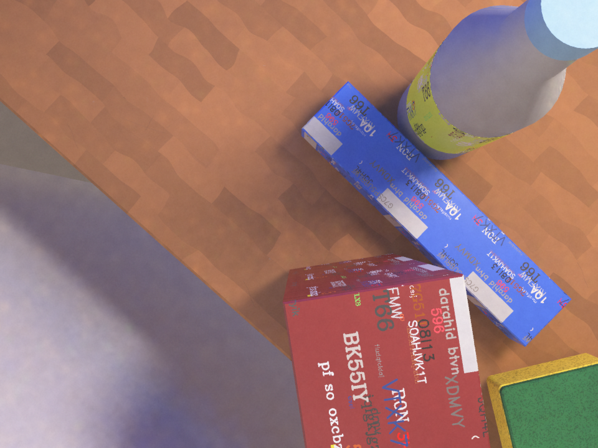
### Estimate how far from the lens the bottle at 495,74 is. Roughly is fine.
29 centimetres.

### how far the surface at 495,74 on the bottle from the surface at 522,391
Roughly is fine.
22 centimetres.

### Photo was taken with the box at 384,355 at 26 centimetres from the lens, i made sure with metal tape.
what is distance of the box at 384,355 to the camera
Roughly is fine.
26 centimetres.

